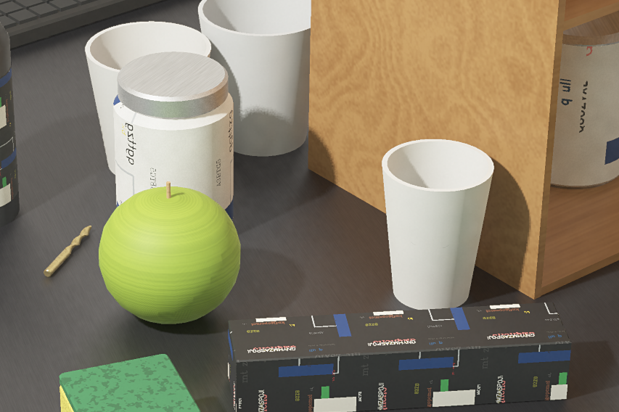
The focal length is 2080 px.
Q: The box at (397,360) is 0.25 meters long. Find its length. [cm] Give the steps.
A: True span = 25.0 cm, as given
No estimate is needed, so the answer is 25.0 cm.
